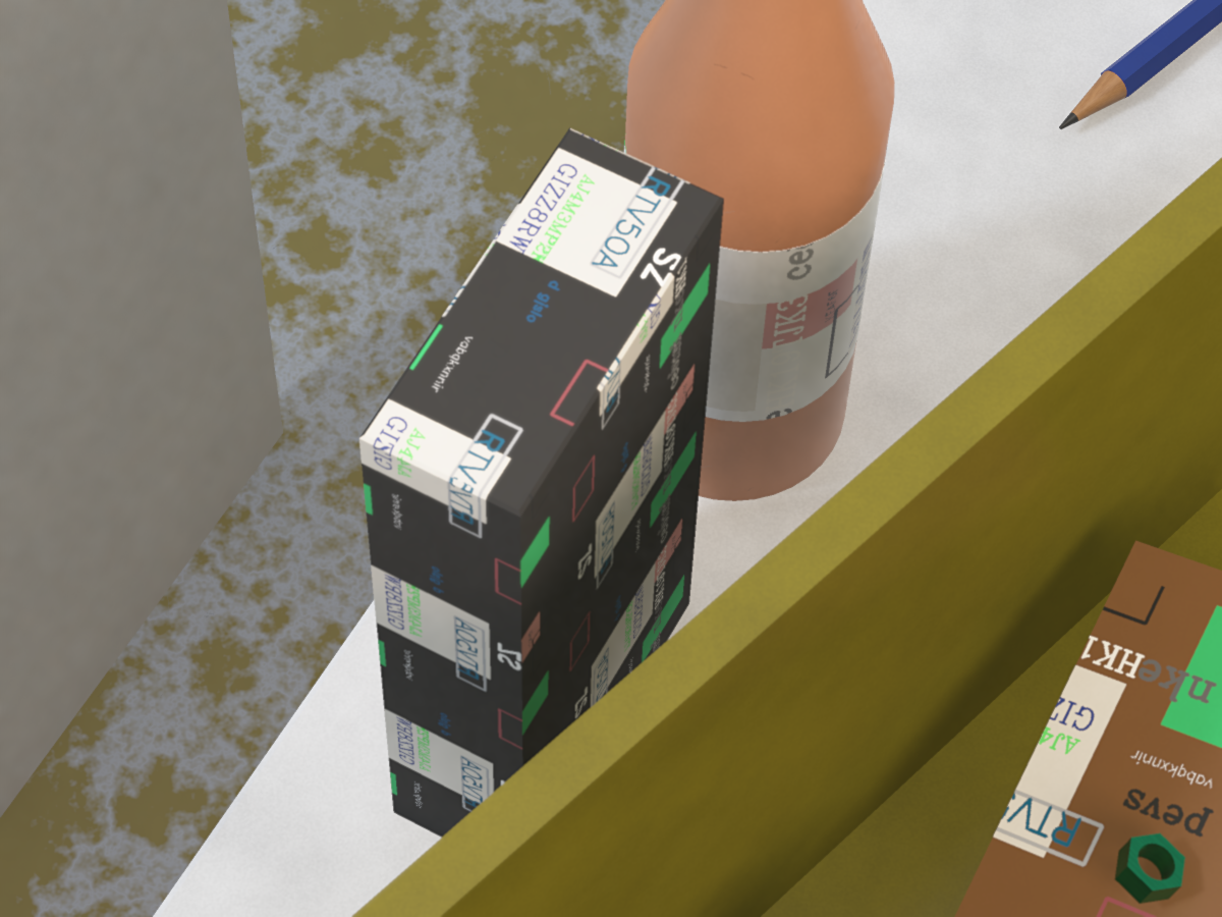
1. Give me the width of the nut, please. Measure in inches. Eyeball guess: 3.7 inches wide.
0.6
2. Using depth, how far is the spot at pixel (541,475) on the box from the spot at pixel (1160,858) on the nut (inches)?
6.9
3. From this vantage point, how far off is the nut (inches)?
28.5
